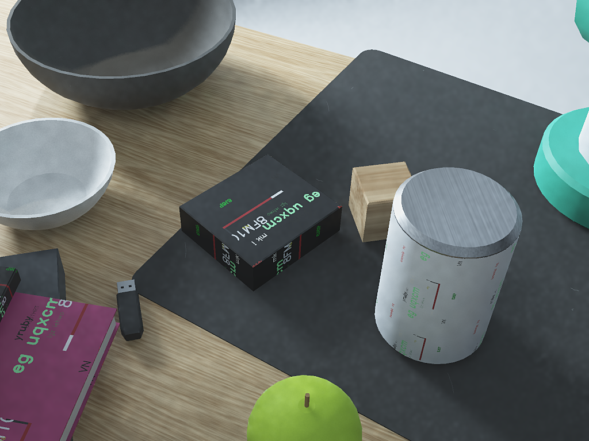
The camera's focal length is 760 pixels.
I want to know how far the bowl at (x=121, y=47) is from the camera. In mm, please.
732 millimetres

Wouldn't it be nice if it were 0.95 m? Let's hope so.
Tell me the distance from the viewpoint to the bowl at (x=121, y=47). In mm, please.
732 millimetres

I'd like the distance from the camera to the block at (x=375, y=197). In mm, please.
540 millimetres

